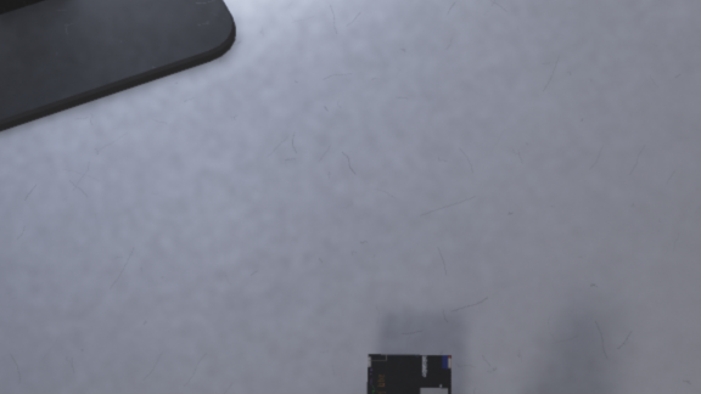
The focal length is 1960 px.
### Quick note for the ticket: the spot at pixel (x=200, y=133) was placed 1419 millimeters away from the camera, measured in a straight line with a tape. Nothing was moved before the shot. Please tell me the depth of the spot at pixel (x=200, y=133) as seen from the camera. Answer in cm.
141.9

